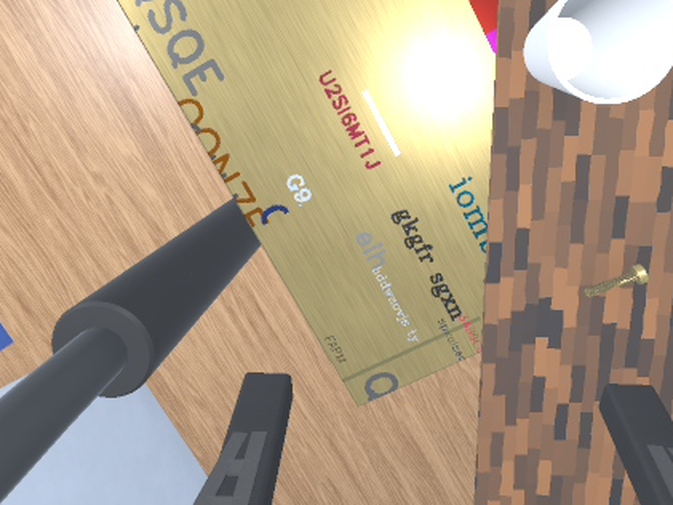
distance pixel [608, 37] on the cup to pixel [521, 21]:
6 centimetres
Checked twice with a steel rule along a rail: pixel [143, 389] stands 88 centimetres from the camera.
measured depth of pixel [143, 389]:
88 centimetres
